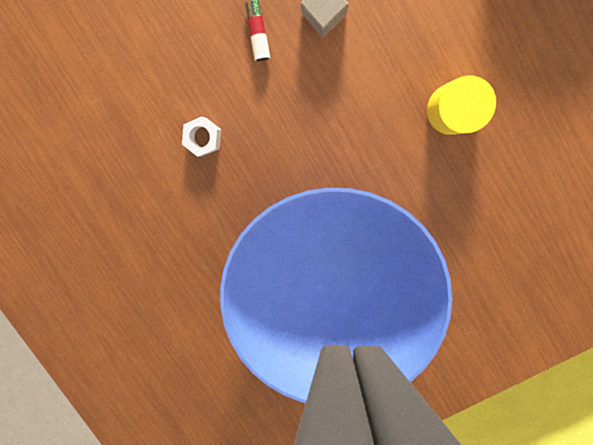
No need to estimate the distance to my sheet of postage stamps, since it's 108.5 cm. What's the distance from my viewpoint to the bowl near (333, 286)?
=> roughly 41.9 cm
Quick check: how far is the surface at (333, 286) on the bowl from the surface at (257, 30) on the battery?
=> roughly 25.7 cm
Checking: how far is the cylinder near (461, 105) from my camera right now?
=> roughly 34.5 cm
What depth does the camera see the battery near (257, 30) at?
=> roughly 37 cm
